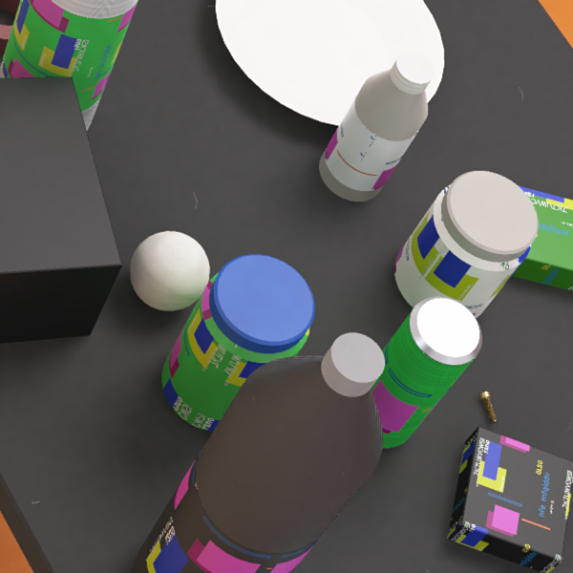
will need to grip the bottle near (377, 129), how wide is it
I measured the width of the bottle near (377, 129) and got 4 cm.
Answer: 4 cm
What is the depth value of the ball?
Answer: about 93.1 cm
